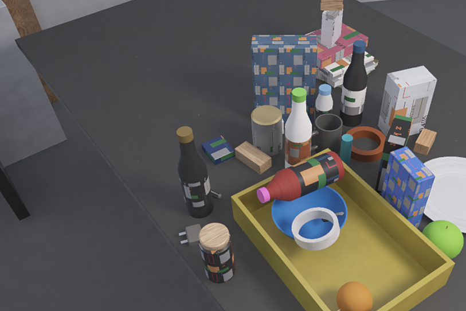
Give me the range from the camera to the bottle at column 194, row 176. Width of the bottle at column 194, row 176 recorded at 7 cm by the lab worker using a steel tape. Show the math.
Actual span = 7.0 cm (as stated)
Opposite edges: (178, 174), (206, 169)
Span in pixels = √((206 − 178)² + (174 − 169)²) = 28 px
Focal length ≈ 480 px
Depth = focal length × actual span / span in pixels = 480 × 7.0 / 28 = 120.0 cm
